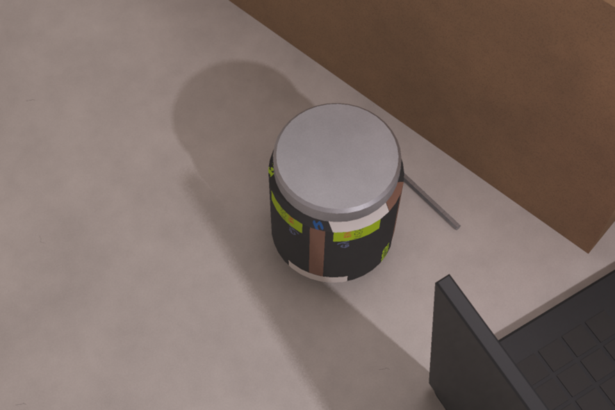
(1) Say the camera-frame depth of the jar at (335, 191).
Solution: 58 centimetres
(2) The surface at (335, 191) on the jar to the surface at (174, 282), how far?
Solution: 15 centimetres
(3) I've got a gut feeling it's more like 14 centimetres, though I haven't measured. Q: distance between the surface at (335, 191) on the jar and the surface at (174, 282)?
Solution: 15 centimetres
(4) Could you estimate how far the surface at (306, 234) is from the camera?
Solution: 61 centimetres
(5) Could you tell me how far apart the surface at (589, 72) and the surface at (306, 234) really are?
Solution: 19 centimetres
